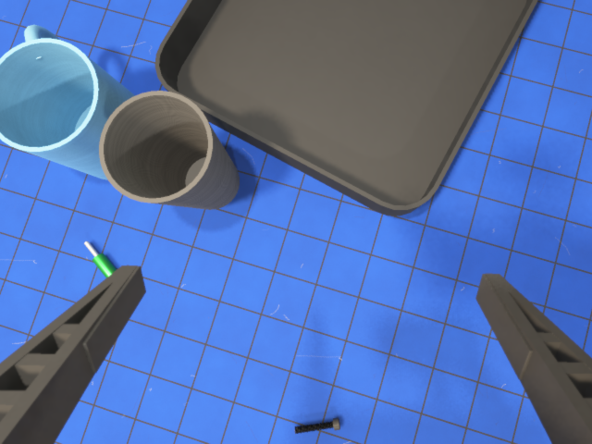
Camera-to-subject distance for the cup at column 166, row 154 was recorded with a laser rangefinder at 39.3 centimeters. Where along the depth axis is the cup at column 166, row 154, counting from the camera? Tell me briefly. That's given as 39.3 centimeters.
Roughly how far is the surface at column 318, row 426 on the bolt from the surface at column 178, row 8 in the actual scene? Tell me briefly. 48.3 centimeters
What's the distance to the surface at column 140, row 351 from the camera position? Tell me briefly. The depth is 42.8 centimeters.
